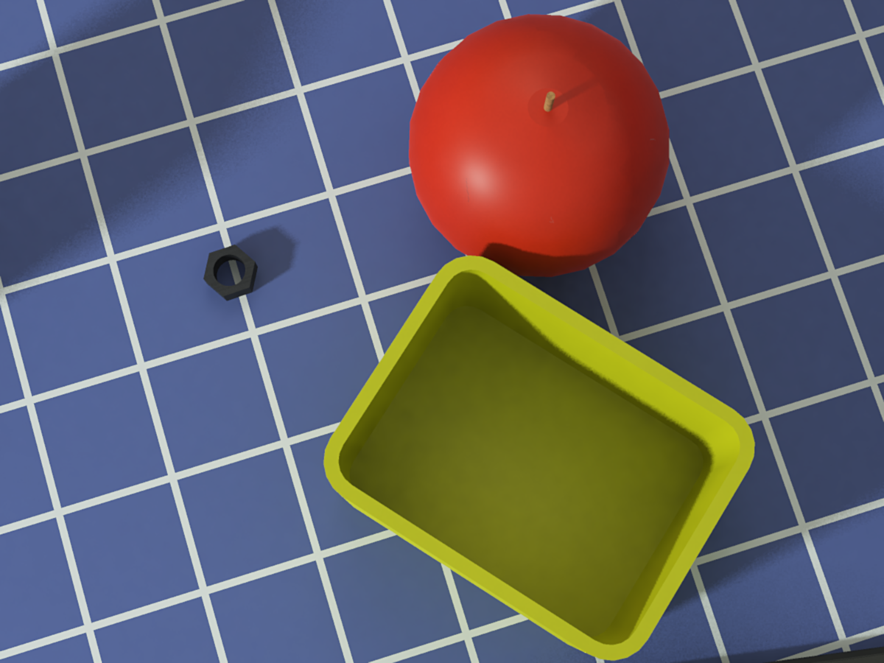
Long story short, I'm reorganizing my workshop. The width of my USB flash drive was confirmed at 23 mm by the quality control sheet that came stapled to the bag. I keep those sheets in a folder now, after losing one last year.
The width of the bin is 110 mm.
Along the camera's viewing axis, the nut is 480 mm out.
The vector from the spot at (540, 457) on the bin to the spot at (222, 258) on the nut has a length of 128 mm.
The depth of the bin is 471 mm.
